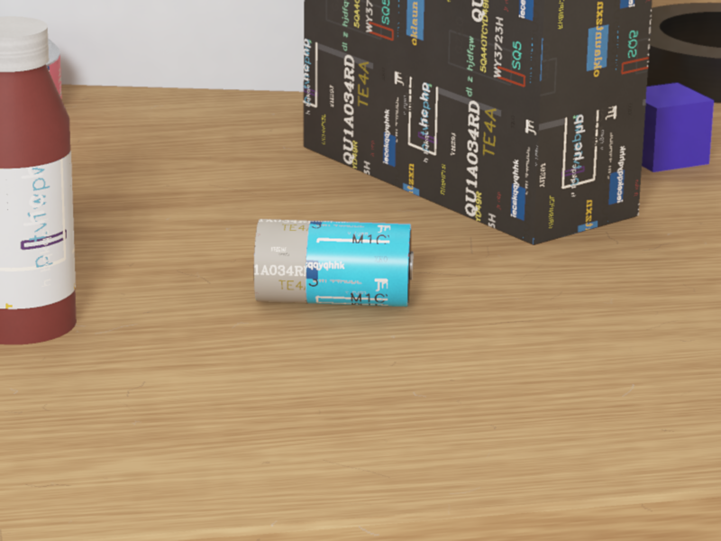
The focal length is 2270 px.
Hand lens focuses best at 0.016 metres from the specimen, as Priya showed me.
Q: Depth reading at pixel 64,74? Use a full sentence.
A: Pixel 64,74 is at a depth of 1.186 metres.
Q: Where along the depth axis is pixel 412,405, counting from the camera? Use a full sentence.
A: Pixel 412,405 has a depth from the camera of 0.82 metres.
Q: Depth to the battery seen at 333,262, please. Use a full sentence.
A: The battery seen at 333,262 sits 0.89 metres from the camera.
